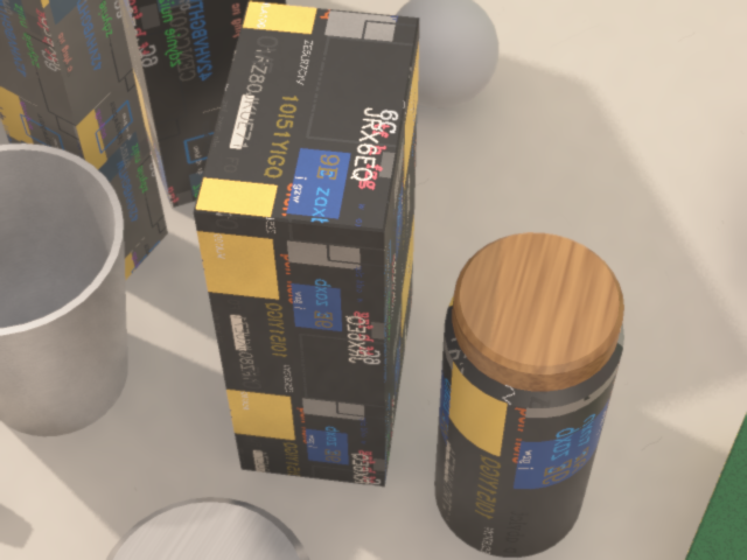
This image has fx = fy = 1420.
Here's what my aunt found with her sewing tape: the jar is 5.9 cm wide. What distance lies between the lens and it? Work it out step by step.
True size ≈ 5.9 cm (given)
Endpoints: (441, 374), (605, 415)
Apparent size = √((605 - 441)² + (415 - 374)²) = 169 px
Depth = focal length · true size / apparent size = 1420 · 5.9 / 169 = 49.6 cm
